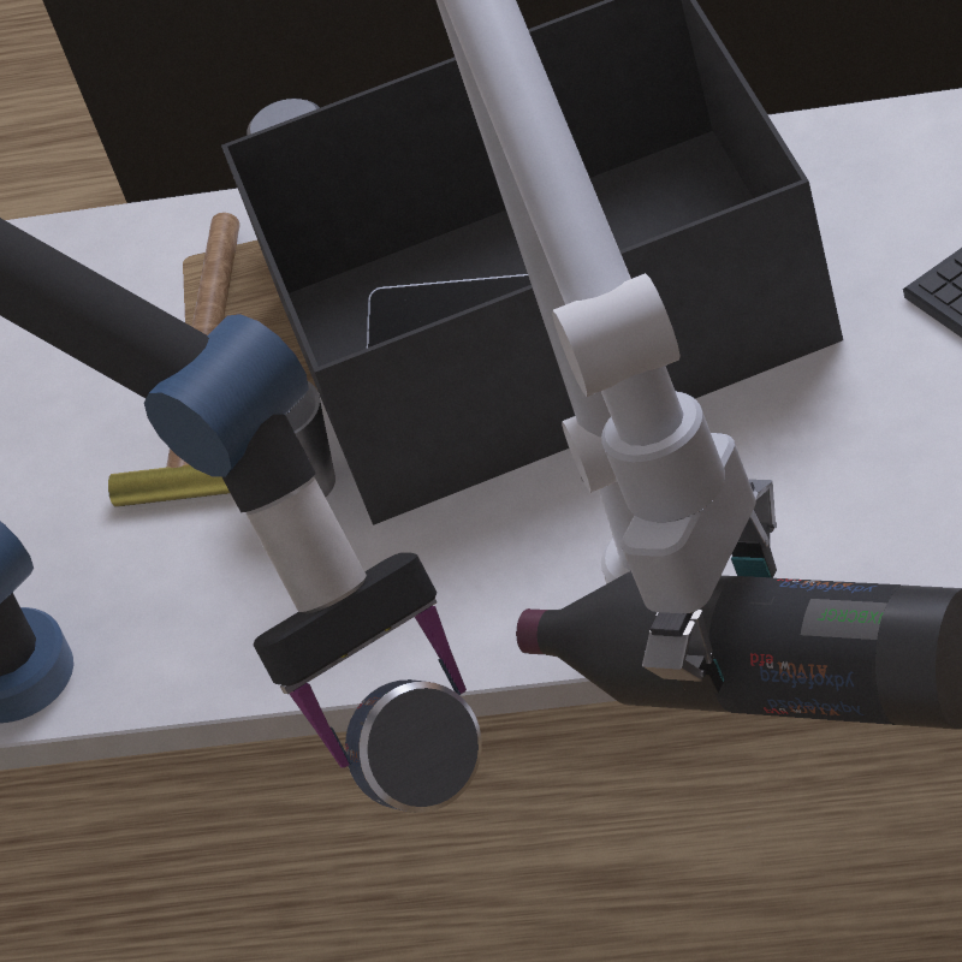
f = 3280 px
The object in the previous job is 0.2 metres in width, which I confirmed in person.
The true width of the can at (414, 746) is 0.09 metres.
